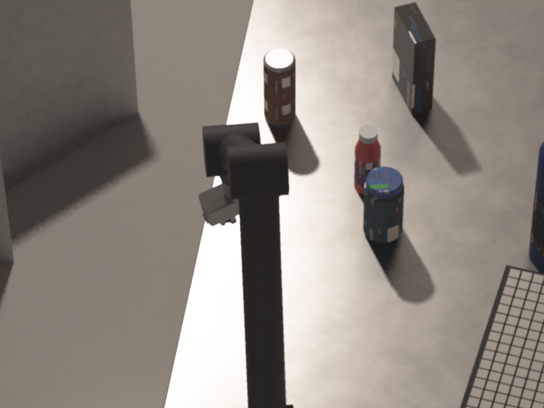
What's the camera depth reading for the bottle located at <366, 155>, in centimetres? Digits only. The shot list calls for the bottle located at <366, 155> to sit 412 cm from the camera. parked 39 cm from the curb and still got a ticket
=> 411
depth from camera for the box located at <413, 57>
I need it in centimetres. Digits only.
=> 419
